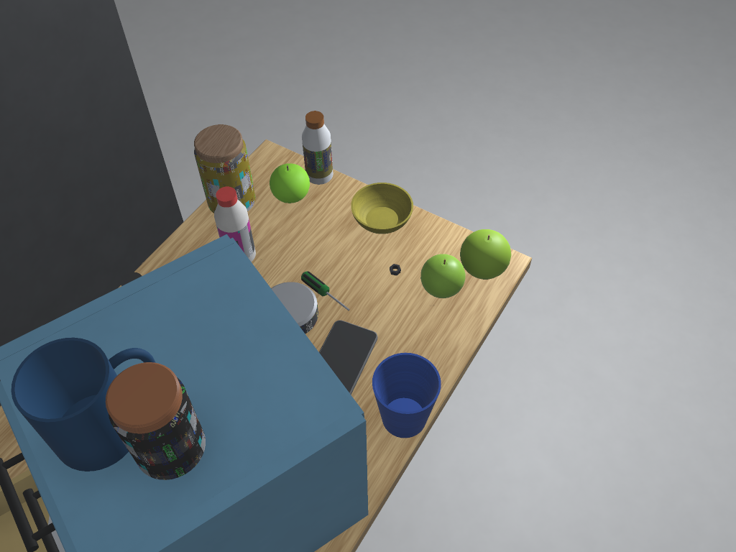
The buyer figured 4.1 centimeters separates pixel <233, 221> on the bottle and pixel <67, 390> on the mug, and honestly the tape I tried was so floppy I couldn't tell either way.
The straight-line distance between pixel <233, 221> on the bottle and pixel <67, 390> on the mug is 44.7 centimeters.
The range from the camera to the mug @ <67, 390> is 74.2 centimeters.
